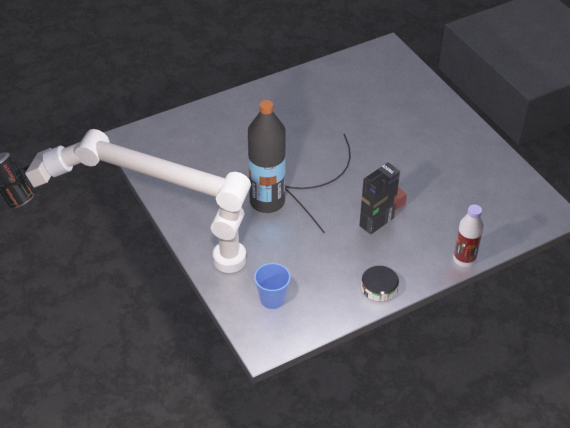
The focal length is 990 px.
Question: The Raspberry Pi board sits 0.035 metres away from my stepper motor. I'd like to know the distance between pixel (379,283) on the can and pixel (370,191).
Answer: Estimated: 0.21 metres.

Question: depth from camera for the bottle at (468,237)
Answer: It's about 2.24 metres away.

